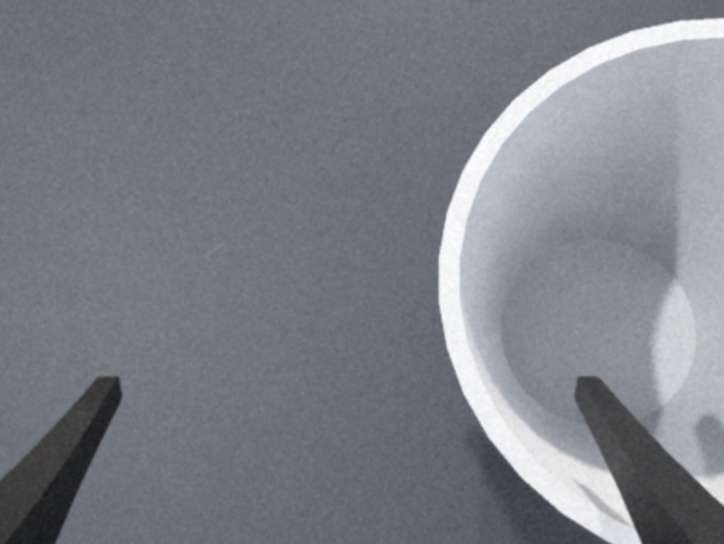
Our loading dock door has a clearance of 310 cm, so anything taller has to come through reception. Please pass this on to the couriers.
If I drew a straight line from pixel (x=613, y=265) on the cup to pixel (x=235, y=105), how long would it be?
12.4 cm.

